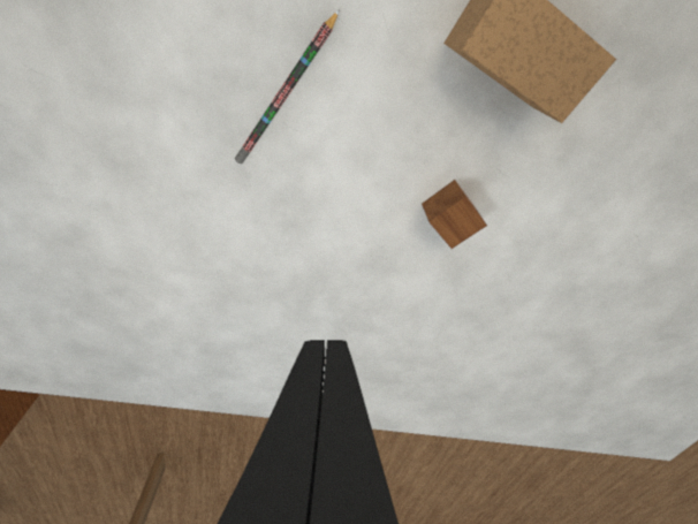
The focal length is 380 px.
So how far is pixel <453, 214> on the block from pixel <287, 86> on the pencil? approx 7 inches
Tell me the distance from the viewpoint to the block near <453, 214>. Its depth is about 13 inches.
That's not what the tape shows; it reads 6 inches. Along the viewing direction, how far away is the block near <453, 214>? From what you told me, 6 inches.
